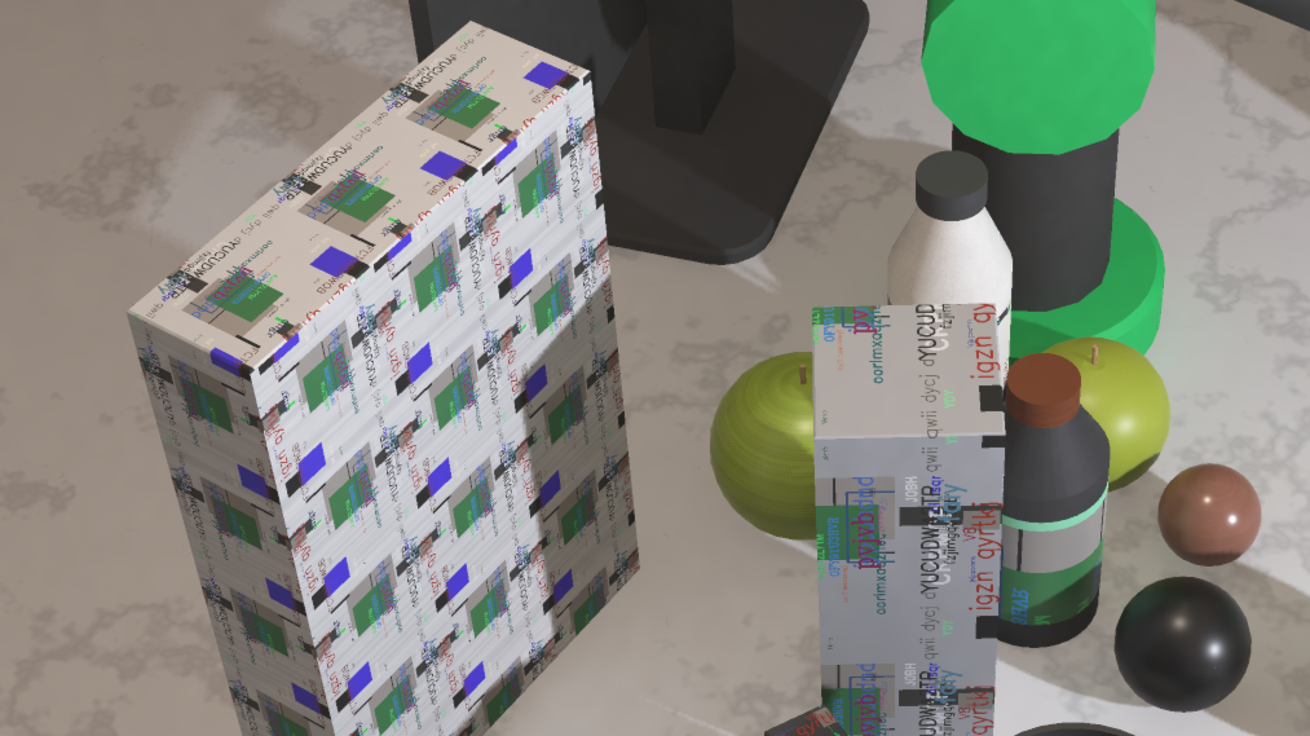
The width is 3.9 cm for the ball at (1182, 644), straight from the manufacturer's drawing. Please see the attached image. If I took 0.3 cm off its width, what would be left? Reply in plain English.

Going by the figure you gave, it's 3.6 cm.

